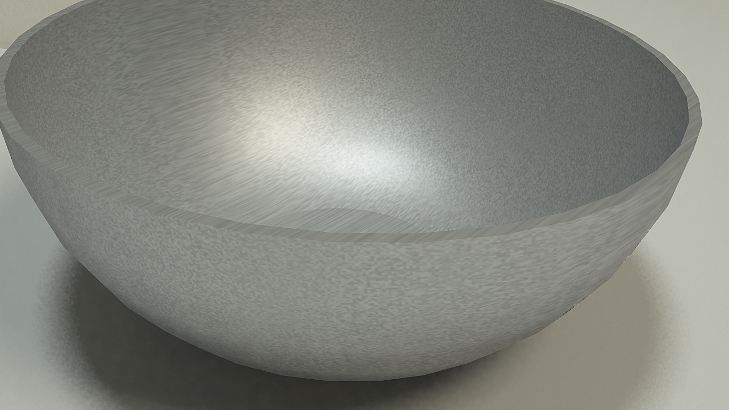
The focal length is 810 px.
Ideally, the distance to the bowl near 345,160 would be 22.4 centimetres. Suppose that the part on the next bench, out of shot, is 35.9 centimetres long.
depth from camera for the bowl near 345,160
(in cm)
30.2 cm
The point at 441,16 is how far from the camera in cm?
29.7 cm
